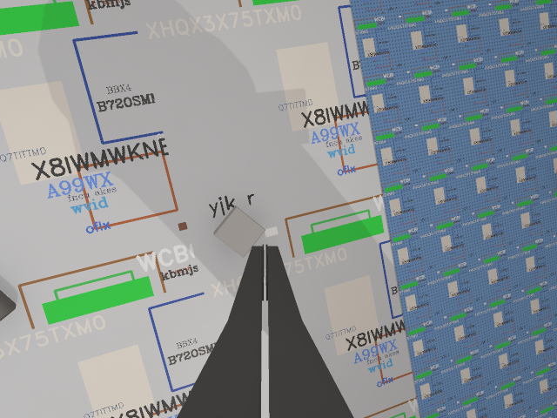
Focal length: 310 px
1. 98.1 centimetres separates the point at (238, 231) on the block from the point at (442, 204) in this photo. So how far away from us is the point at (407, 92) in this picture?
approx. 92.2 centimetres
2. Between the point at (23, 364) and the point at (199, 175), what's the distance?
approx. 13 centimetres
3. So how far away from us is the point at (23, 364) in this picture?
approx. 15.2 centimetres
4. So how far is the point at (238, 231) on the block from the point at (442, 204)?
98.1 centimetres
